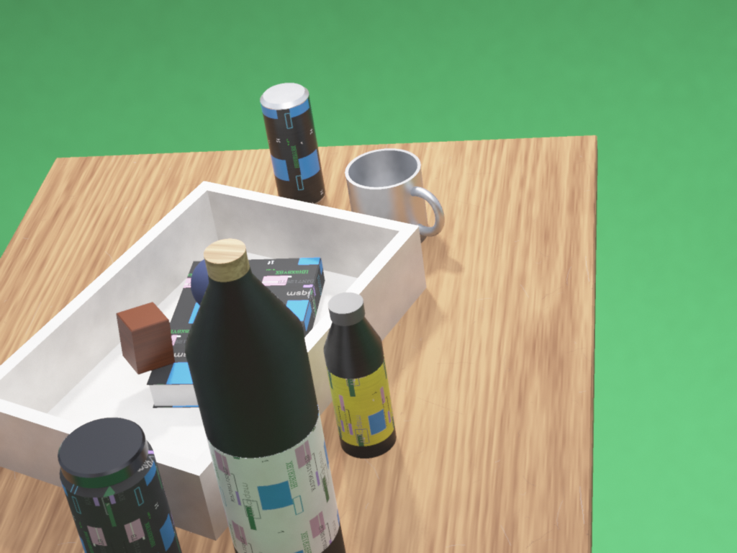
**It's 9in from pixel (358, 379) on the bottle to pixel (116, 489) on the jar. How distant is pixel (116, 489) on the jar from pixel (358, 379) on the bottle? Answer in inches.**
9

